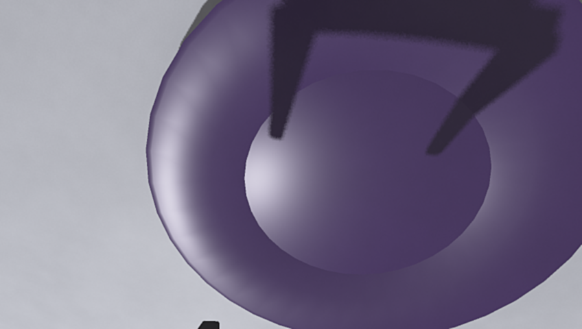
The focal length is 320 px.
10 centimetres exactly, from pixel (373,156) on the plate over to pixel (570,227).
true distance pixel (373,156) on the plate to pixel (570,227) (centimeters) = 10
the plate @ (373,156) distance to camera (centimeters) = 15.6
